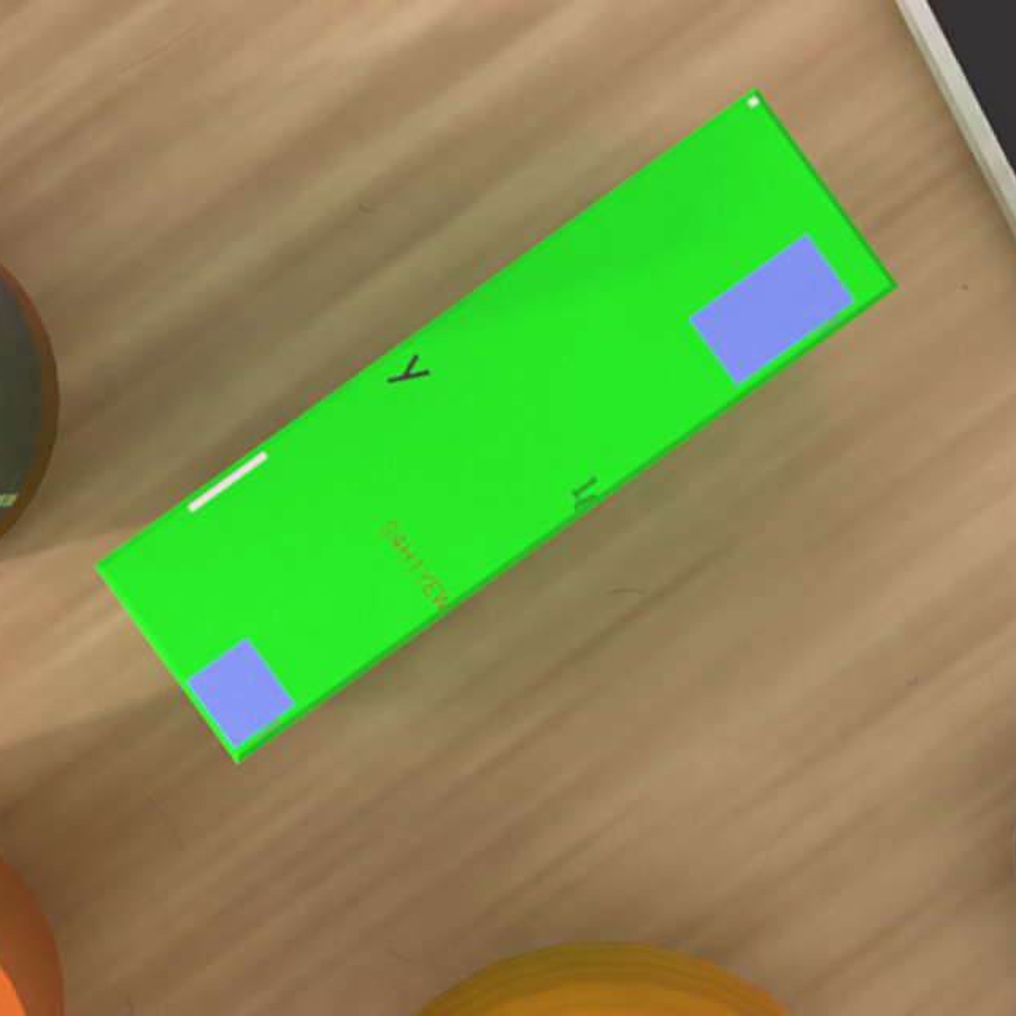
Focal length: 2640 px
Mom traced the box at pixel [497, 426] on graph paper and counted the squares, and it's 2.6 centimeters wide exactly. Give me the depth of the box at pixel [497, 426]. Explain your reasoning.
Actual size = 2.6 cm (as stated)
Edges: (425, 327), (568, 524)
Apparent size = sqrt((568 - 425)**2 + (524 - 327)**2) = 243 px
Distance = focal length * actual size / apparent size = 2640 * 2.6 / 243 = 28.2 cm
